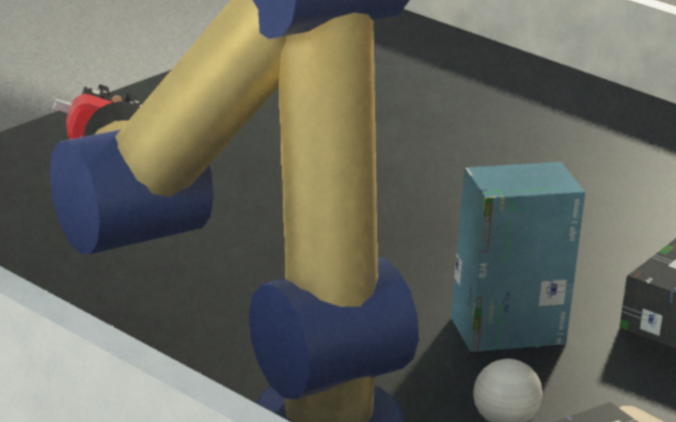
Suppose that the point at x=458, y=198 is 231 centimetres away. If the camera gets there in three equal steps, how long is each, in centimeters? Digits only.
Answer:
77
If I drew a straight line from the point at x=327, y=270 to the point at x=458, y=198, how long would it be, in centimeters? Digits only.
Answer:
65
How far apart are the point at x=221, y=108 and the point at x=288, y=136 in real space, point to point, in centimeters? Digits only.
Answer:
7
